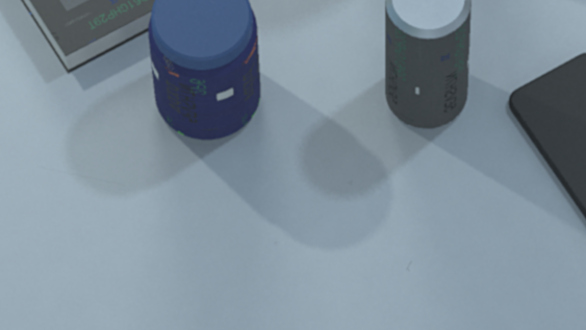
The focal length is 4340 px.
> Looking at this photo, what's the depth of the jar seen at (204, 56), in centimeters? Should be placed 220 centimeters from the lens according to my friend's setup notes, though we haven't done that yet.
268 centimeters
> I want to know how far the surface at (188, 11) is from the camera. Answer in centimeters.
269 centimeters
